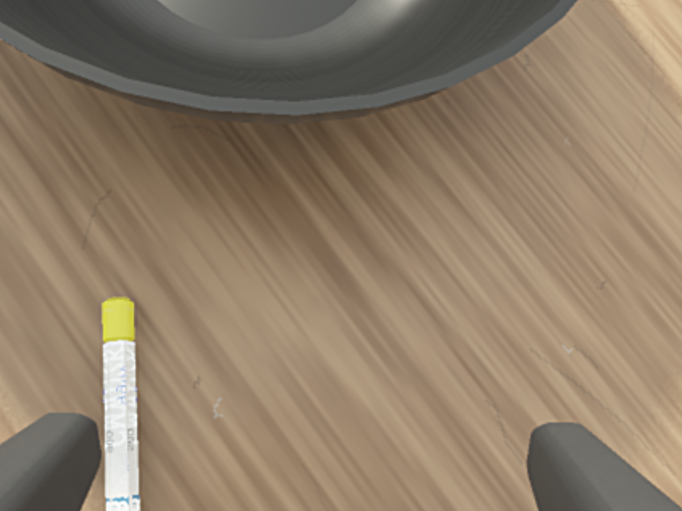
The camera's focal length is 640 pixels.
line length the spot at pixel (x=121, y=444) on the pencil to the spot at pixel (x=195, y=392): 2.2cm
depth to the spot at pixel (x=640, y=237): 19.9cm
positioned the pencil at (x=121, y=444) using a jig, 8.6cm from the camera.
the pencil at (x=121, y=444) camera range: 8.6cm
